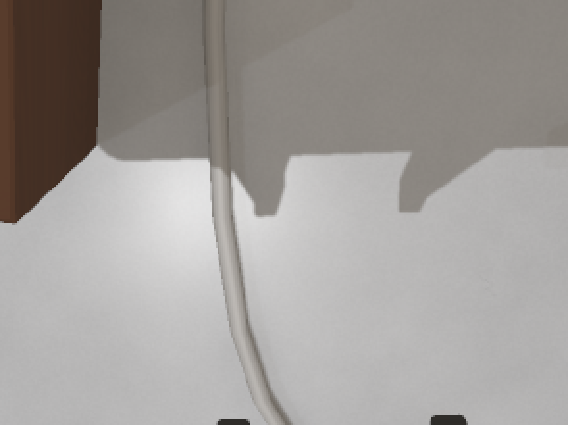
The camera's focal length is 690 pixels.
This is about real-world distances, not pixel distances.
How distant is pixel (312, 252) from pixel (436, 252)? Just about 2.9 cm.
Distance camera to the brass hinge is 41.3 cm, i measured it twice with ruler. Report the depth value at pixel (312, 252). 16.1 cm, roughly.
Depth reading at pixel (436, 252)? 16.2 cm.
